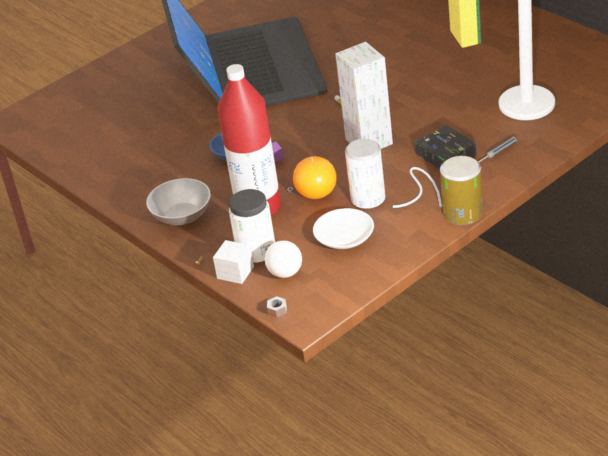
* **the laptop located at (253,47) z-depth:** 3.16 metres
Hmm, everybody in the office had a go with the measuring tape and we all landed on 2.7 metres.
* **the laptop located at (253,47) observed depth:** 2.7 metres
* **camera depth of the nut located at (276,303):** 2.13 metres
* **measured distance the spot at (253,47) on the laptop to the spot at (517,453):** 0.93 metres
